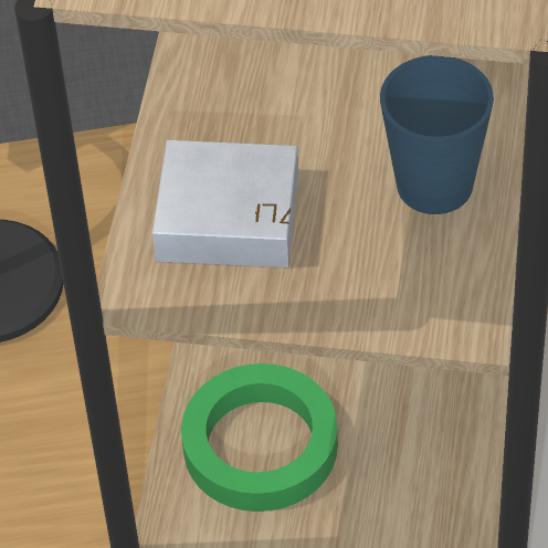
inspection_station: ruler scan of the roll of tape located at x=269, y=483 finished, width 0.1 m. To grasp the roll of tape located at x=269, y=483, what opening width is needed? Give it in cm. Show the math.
Real span = 10.0 cm, as given
There's nothing to calculate: the width is 10.0 cm.
